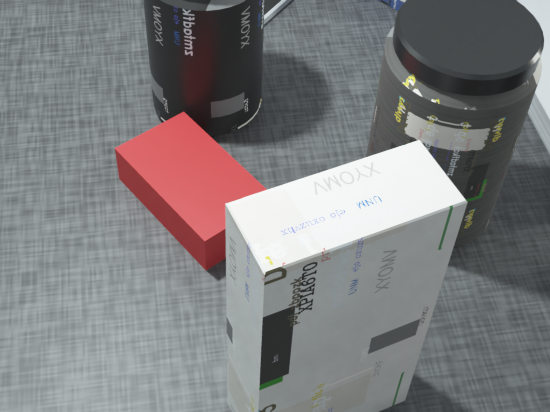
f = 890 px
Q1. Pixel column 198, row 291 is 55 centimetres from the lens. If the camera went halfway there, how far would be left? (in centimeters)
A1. Going by the figure you gave, it's 27.5 centimetres.

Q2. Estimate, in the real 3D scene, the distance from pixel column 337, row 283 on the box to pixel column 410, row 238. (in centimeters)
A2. It comes to 3.6 centimetres.

